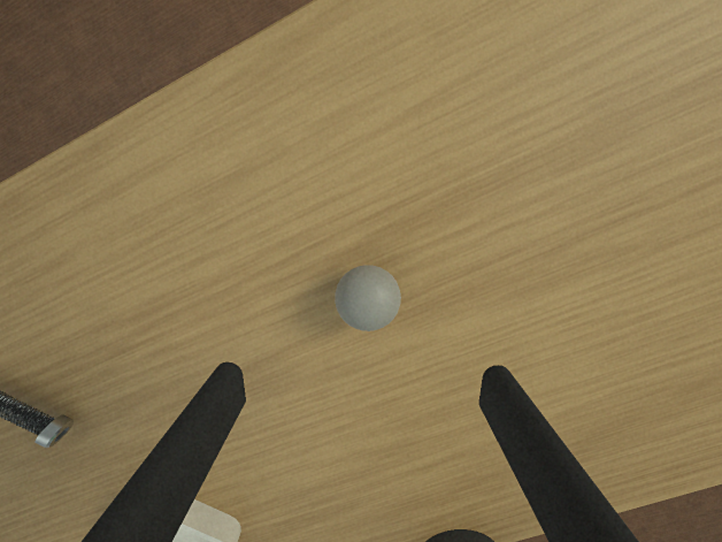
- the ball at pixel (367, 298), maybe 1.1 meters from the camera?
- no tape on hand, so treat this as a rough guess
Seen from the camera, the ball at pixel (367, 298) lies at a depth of 0.19 meters.
